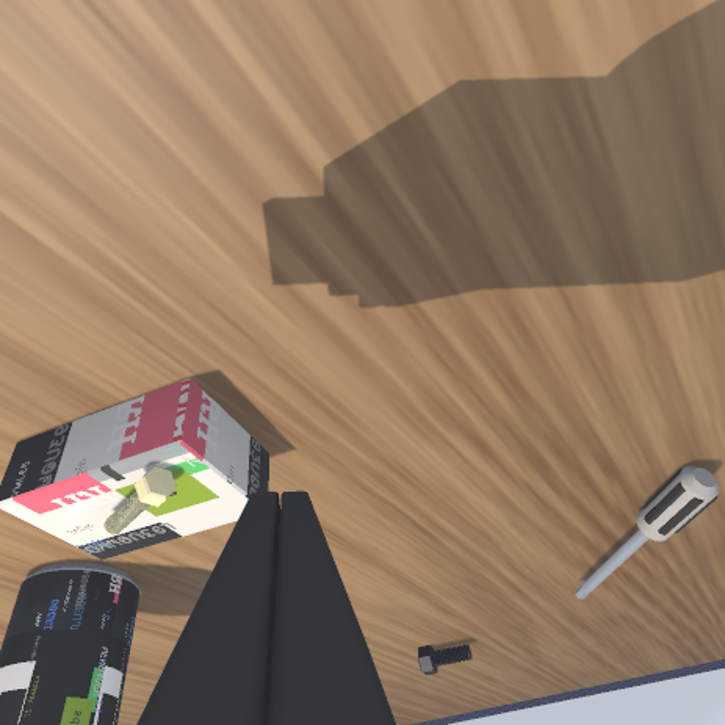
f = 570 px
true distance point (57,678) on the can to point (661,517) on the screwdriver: 26 centimetres
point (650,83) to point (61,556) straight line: 28 centimetres
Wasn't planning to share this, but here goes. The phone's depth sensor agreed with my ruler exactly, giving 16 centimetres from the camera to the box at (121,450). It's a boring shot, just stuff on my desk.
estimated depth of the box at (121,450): 16 centimetres
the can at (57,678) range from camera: 22 centimetres
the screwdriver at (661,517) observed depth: 24 centimetres
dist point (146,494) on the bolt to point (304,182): 9 centimetres
